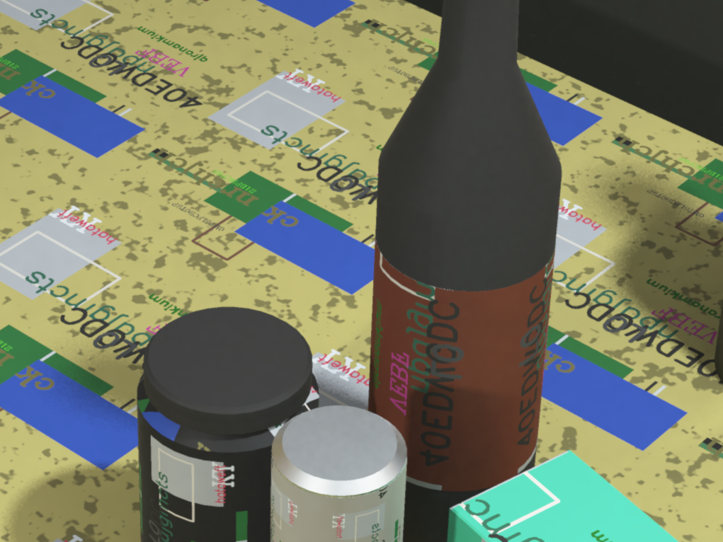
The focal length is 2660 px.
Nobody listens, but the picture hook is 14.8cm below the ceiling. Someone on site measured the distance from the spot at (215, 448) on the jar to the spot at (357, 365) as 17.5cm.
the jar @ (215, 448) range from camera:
93.1cm
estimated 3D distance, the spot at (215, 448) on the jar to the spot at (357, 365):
17.5cm
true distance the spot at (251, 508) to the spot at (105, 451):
11.9cm
